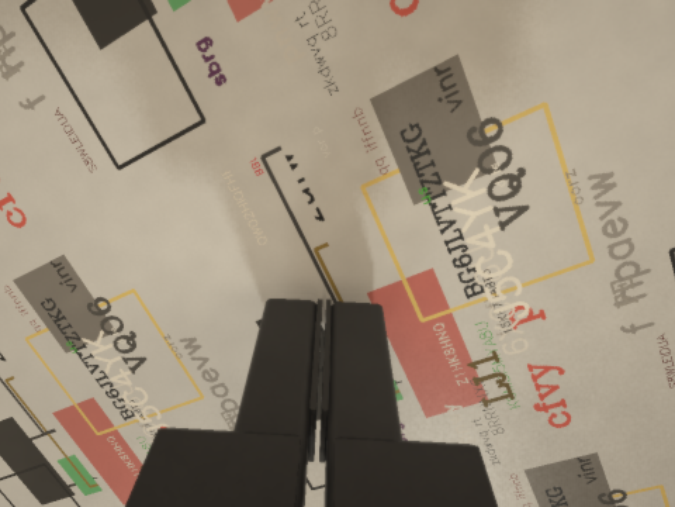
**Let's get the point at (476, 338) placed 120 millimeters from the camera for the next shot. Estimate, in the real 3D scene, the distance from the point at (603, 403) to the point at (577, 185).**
approx. 58 millimeters

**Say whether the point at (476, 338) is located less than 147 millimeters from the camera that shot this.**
yep

